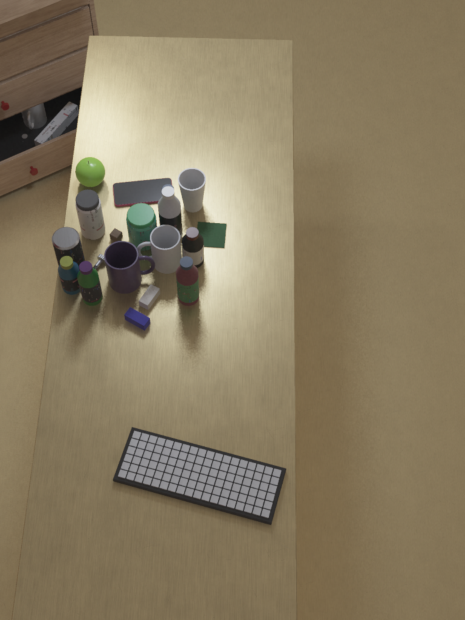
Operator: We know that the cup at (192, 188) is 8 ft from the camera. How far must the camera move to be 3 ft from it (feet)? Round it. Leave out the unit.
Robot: 5
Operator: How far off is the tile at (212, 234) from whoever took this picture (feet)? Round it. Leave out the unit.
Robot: 8
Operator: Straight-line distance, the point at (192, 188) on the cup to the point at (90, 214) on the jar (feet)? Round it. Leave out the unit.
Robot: 1
